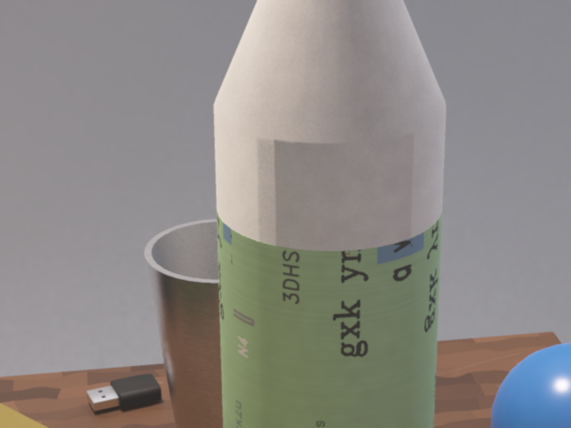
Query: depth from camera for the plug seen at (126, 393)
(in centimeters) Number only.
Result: 62.7
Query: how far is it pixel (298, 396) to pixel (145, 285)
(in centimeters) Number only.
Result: 176.8
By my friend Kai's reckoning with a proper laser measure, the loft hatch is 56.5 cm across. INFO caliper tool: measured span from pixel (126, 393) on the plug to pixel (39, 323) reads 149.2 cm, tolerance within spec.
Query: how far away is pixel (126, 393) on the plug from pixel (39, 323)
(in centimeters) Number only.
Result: 149.2
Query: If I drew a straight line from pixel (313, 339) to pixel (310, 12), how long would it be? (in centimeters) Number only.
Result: 10.5
